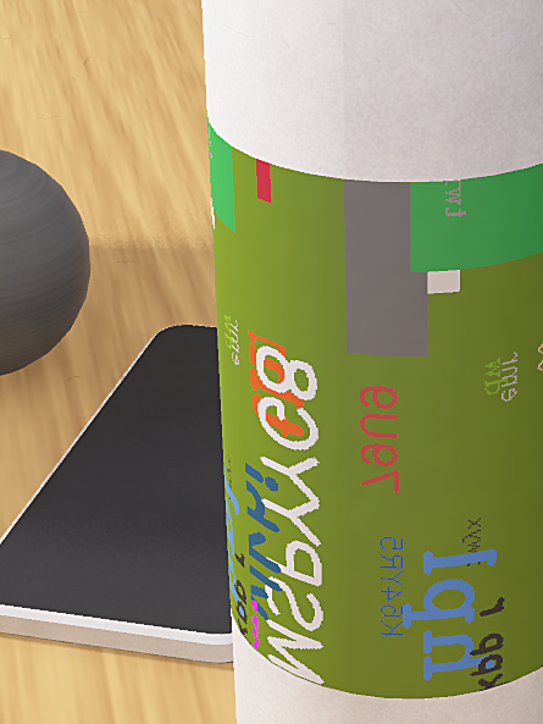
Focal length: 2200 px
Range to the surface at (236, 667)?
46.6 cm
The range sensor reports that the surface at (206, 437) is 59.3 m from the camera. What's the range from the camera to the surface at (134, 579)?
53.2 cm
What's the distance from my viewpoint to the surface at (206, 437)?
Roughly 59.3 cm. The 59.3 m figure must have the wrong number or unit.
